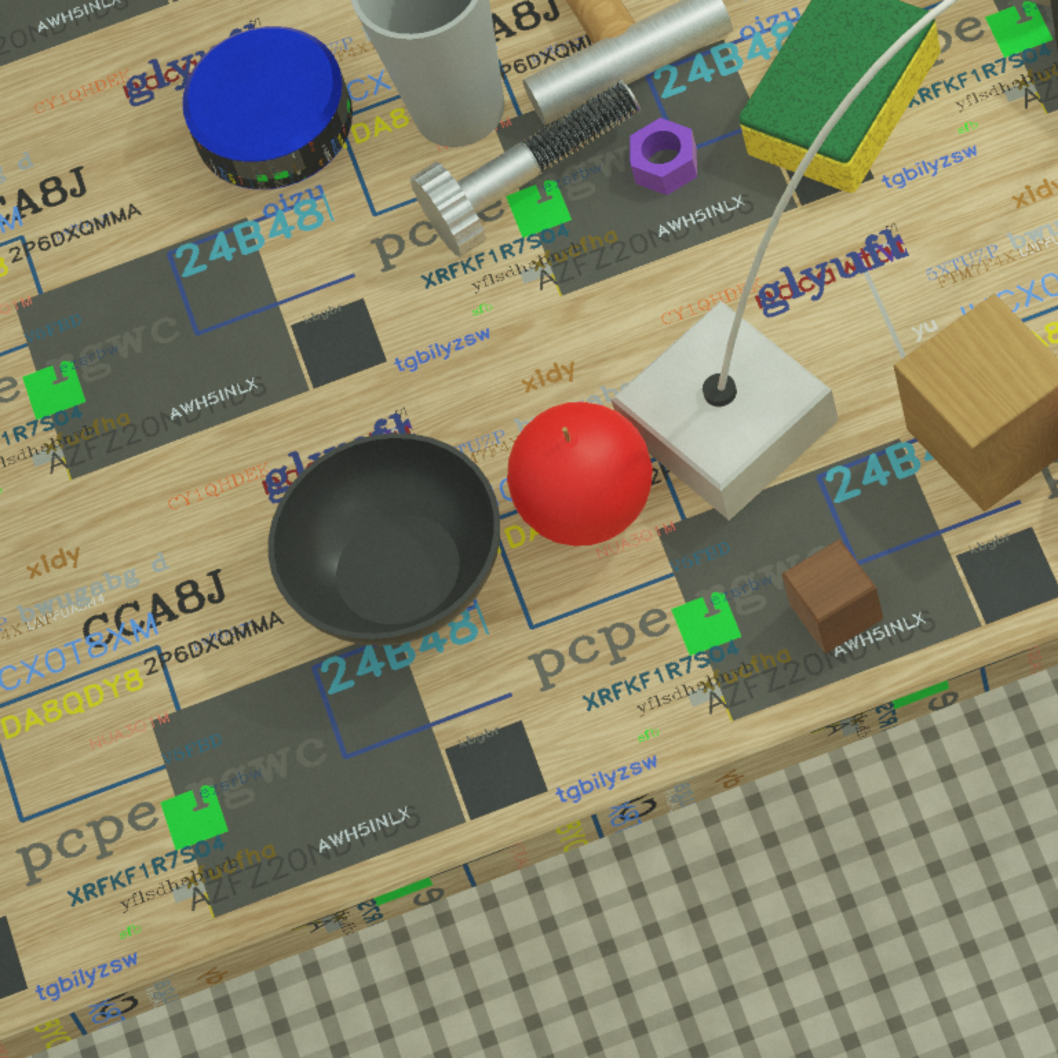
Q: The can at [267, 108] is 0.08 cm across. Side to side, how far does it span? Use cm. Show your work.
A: 0.08 cm can't be right, so I'll go by the picture.
Depth ≈ 251.4 cm
Endpoints: (193, 137), (343, 77)
Size in pixels = √((343 − 193)² + (137 − 77)²) = 162 px
Focal length ≈ 4850 px
Physical size = depth × size in pixels / focal length = 251.4 × 162 / 4850 = 8.4 cm
